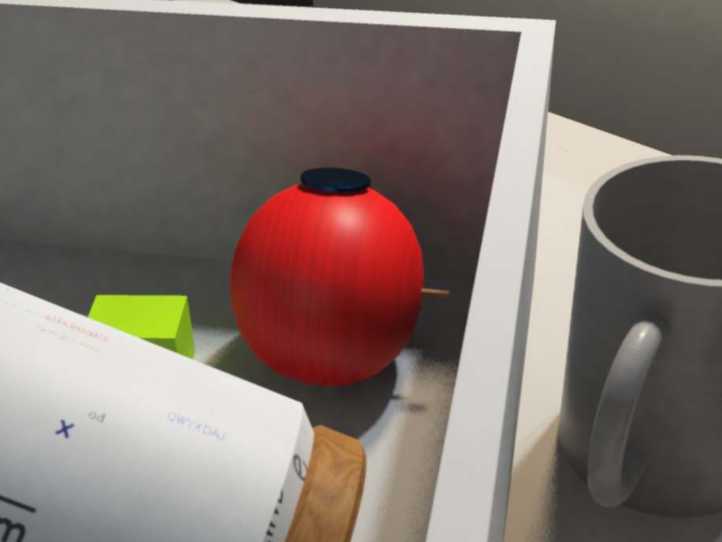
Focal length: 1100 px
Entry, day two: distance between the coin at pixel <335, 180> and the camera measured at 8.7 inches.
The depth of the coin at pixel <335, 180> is 8.7 inches.
